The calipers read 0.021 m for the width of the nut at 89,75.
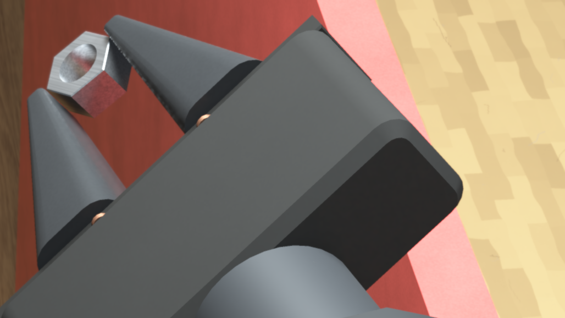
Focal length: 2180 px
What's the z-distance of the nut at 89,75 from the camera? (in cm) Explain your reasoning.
Actual size = 2.1 cm (your figure)
Edges: (58, 100), (119, 50)
Size in the image = √((119 − 58)² + (100 − 50)²) = 79 px
Depth = focal length × actual size ÷ size in the image = 2180 × 2.1 ÷ 79 = 57.9 cm
